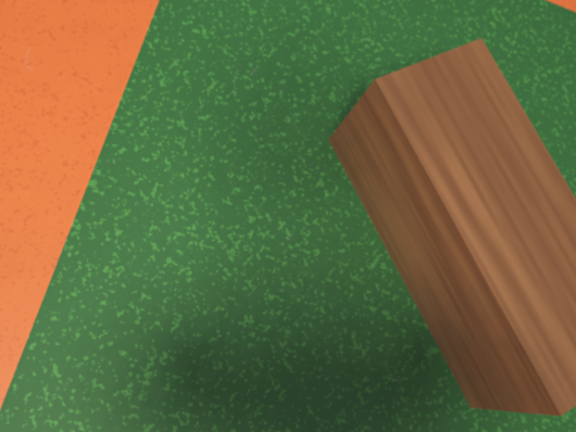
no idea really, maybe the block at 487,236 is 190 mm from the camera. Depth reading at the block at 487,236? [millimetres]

roughly 209 millimetres

